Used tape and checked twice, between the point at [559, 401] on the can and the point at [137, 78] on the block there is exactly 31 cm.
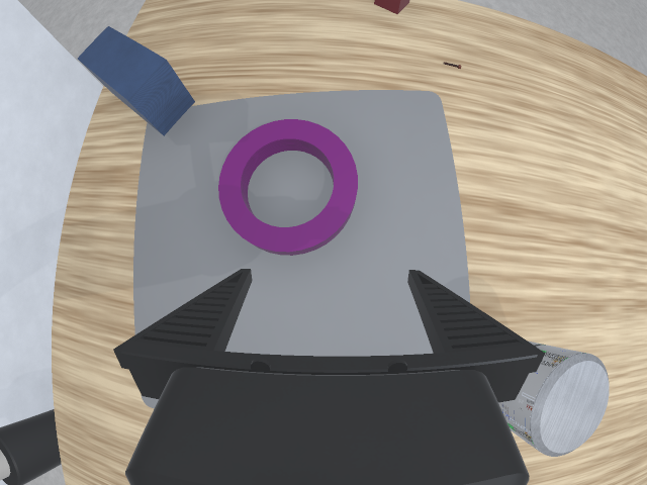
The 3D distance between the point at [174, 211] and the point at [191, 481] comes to 22.2 cm.
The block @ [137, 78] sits 18.3 cm from the camera.
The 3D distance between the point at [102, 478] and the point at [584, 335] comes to 44.6 cm.
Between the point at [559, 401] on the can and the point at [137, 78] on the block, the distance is 31 cm.
